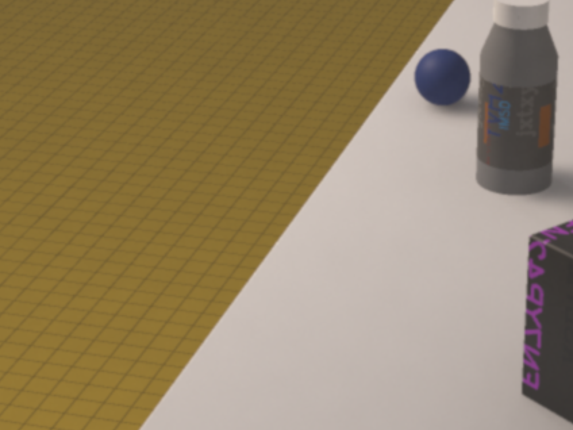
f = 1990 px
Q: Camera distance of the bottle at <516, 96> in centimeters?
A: 106.9 cm
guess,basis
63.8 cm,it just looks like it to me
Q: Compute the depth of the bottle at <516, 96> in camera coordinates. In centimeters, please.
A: 106.9 cm
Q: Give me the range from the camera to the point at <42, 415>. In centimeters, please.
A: 224.3 cm
